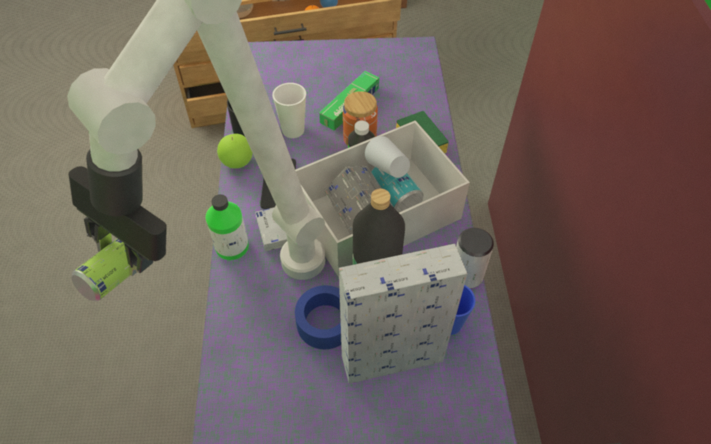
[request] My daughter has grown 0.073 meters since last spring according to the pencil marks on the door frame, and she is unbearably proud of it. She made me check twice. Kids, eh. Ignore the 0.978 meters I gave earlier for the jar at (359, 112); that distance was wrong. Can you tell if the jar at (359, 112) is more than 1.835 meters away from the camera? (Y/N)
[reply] N
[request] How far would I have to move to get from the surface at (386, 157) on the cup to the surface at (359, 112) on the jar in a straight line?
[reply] approximately 0.174 meters
